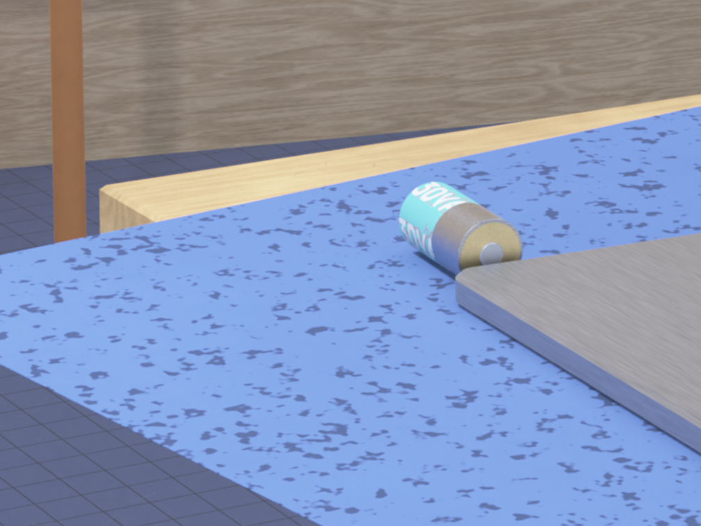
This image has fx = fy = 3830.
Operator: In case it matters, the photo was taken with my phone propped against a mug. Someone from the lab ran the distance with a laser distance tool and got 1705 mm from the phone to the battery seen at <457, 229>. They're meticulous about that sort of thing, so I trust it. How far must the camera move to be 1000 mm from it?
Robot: 705 mm
